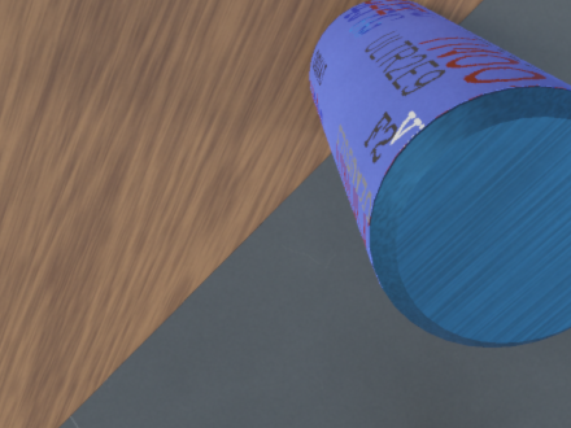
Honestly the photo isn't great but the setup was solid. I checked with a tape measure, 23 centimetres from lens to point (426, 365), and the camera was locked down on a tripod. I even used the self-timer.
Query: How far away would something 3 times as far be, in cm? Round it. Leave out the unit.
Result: 69
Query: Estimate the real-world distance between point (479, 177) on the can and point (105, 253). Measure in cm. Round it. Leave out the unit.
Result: 14
